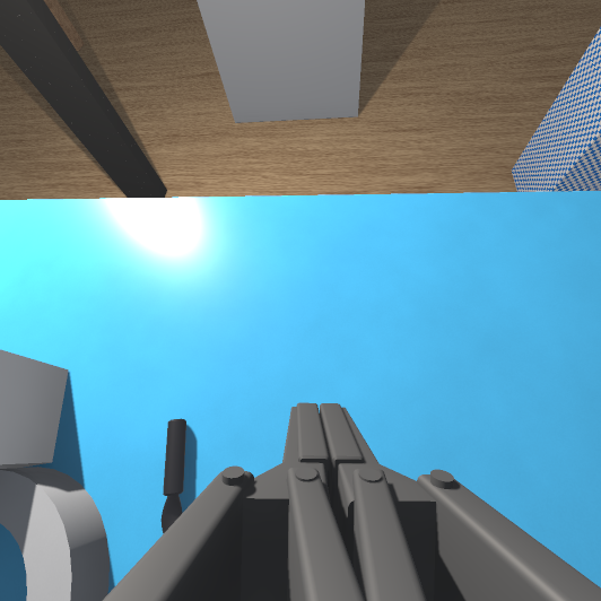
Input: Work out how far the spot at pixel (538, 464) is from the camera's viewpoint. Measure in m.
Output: 0.15 meters
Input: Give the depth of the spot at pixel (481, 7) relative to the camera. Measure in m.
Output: 1.81 meters
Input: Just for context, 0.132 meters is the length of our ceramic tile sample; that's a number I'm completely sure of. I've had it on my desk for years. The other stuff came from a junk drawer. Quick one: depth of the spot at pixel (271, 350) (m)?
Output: 0.186 meters
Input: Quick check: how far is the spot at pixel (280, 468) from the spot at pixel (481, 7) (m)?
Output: 2.656 meters
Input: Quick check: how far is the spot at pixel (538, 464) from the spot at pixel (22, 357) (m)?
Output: 0.261 meters
